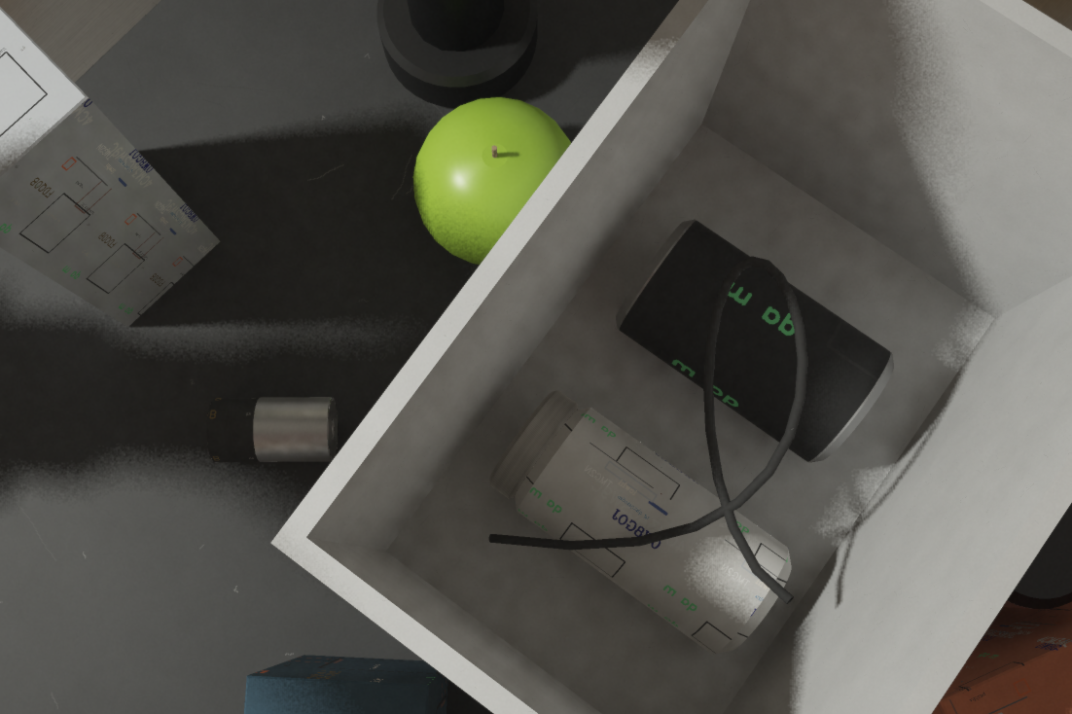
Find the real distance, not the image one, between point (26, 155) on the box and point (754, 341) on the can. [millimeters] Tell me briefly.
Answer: 322 mm or so.
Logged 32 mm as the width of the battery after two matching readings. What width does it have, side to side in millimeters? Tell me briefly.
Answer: It's 32 mm, as stated.
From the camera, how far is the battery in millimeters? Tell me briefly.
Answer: Depth: 575 mm.
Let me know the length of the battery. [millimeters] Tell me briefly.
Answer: It's 65 mm long.
